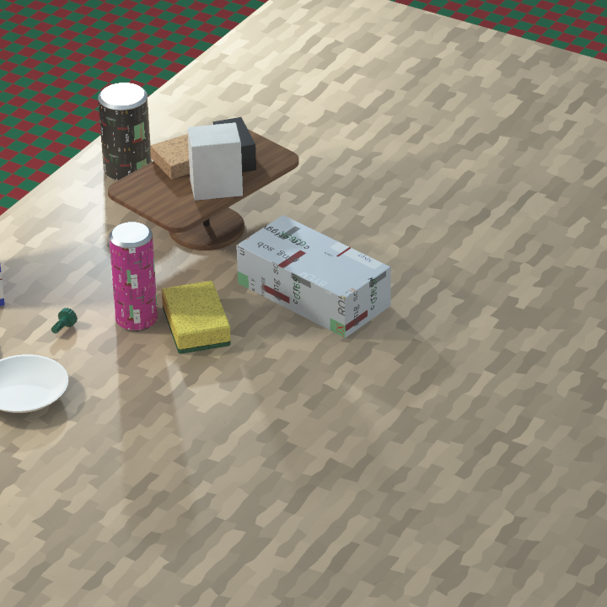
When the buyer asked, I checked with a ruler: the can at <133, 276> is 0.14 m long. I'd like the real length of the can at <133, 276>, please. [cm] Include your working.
Physical span ≈ 14.0 cm (given)
So the length is 14.0 cm.
